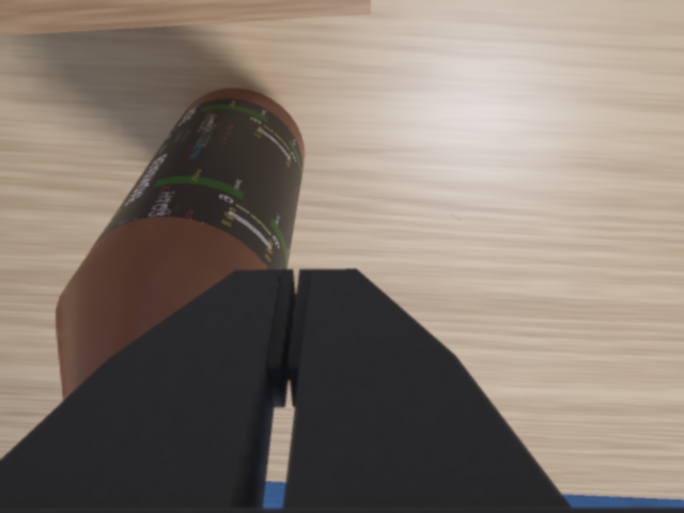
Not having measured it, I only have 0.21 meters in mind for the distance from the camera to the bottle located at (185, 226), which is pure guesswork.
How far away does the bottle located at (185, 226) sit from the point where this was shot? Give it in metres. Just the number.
0.17
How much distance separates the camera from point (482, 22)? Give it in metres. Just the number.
0.254
